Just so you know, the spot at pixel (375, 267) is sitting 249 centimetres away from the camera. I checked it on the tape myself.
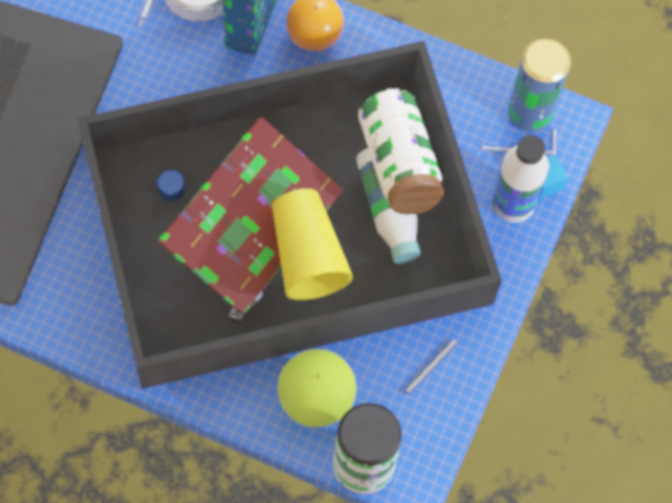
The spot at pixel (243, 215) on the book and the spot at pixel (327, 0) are 37 centimetres apart.
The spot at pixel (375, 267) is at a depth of 249 centimetres.
